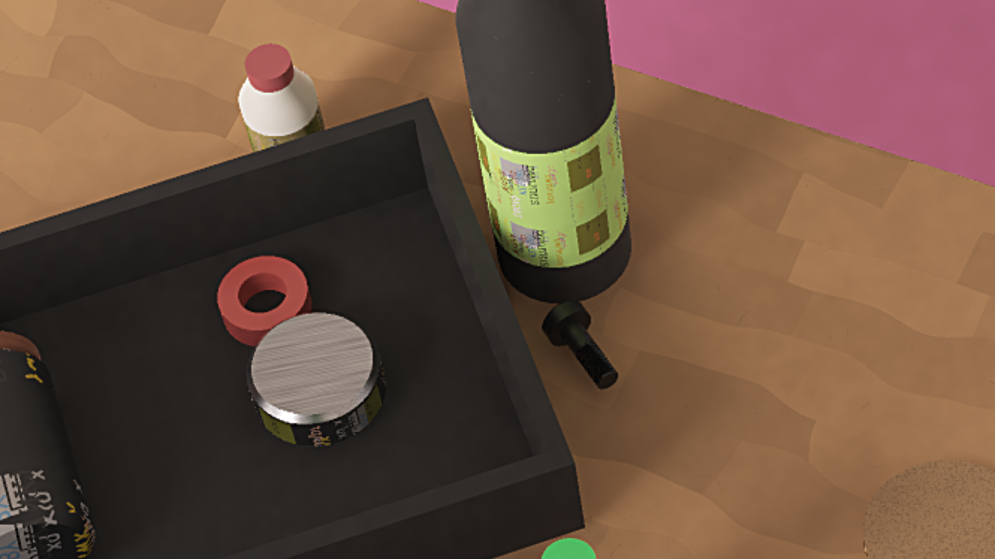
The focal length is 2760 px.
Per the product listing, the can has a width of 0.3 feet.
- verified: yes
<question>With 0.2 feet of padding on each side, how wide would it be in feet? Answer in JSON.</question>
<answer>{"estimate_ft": 0.7}</answer>
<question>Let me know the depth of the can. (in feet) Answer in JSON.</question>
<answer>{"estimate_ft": 6.2}</answer>
